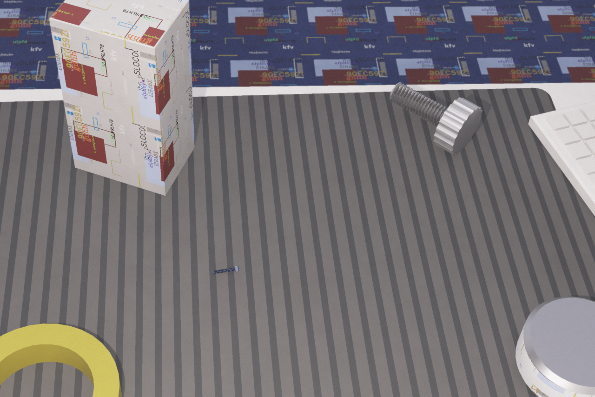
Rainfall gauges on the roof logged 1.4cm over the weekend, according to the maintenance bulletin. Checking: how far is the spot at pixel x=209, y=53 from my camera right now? 209cm.
